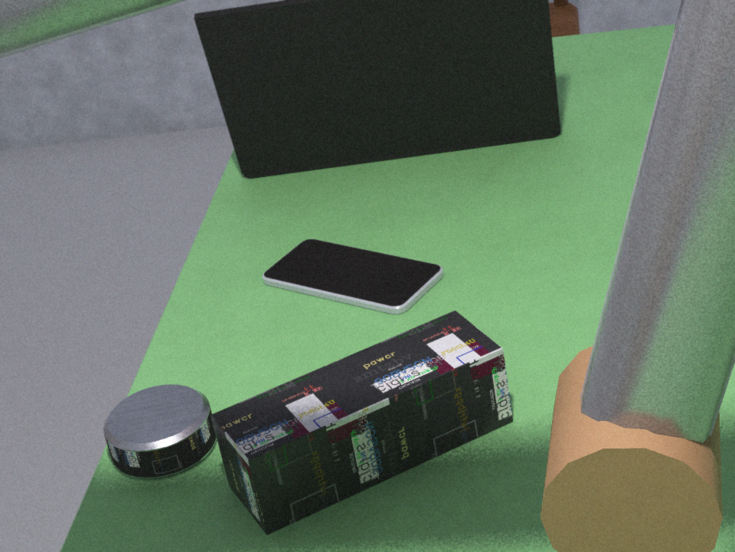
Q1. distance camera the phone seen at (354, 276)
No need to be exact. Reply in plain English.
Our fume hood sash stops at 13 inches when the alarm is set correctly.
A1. I'd estimate 54 inches.

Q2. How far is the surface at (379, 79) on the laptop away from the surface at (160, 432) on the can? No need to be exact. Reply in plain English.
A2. About 19 inches.

